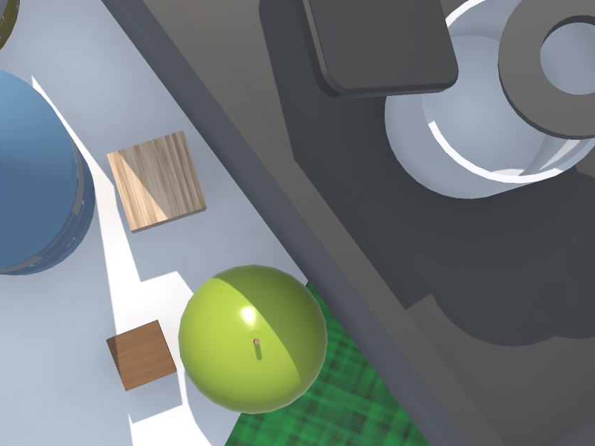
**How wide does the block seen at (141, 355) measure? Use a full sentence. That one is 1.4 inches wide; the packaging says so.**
Edge to edge, the block seen at (141, 355) spans 1.4 inches.

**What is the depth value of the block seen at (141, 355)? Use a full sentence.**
The block seen at (141, 355) is at a depth of 40.6 inches.

